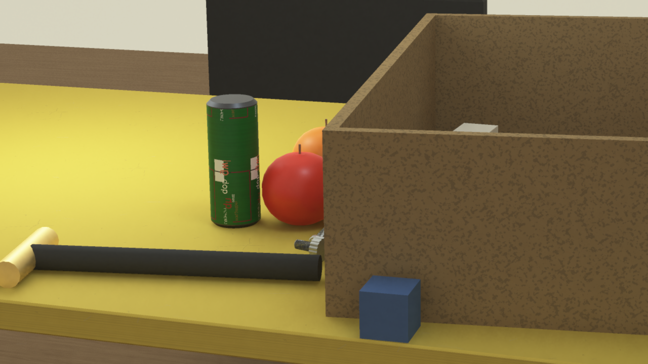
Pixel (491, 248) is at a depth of 4.5 feet.
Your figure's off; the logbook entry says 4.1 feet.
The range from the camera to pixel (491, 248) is 4.1 feet.
